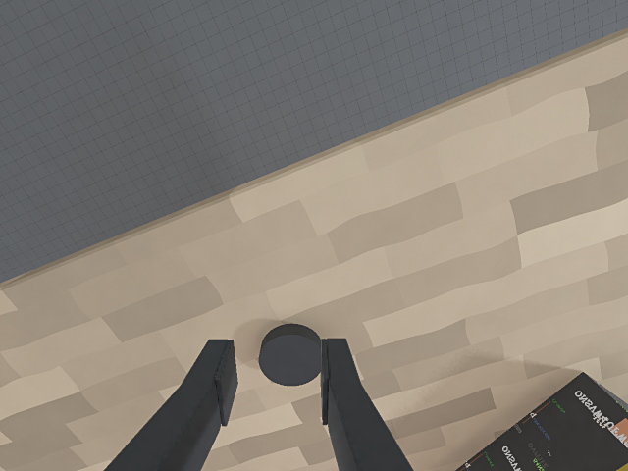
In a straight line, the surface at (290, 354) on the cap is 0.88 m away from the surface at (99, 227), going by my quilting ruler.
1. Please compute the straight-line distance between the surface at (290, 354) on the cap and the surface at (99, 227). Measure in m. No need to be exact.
A straight line from the surface at (290, 354) on the cap to the surface at (99, 227) would be 0.88 m long.
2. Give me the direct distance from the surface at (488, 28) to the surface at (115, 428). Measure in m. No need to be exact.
The distance from the surface at (488, 28) to the surface at (115, 428) is 0.99 m.
